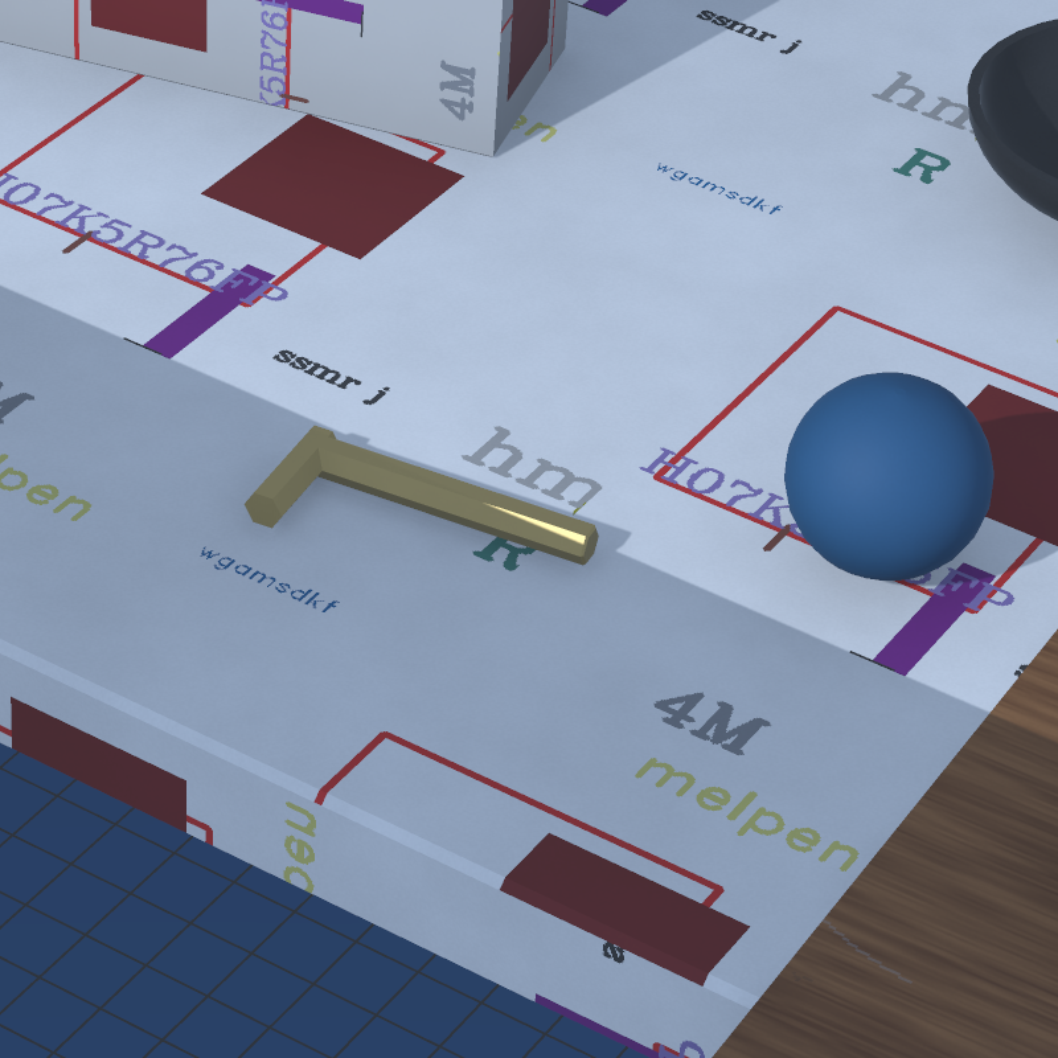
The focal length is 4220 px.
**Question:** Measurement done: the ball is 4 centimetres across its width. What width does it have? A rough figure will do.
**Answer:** 4 centimetres

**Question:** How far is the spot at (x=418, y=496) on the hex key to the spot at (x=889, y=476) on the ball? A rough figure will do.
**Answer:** It comes to 10 centimetres.

